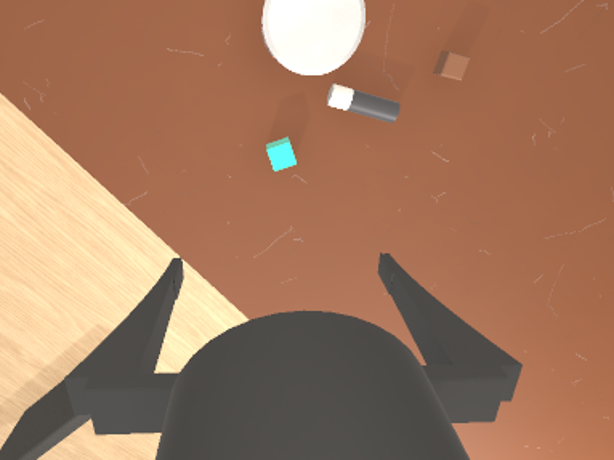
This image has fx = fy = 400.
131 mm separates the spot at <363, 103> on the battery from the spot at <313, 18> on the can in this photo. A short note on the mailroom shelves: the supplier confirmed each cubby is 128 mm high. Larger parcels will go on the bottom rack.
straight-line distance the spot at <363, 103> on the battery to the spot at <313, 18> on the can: 131 mm
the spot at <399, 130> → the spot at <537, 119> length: 148 mm
